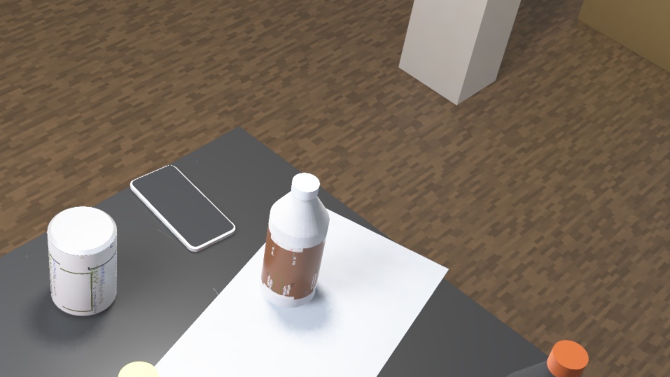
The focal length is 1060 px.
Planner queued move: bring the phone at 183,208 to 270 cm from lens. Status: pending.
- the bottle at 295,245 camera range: 118.3 cm.
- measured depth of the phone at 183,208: 134.1 cm.
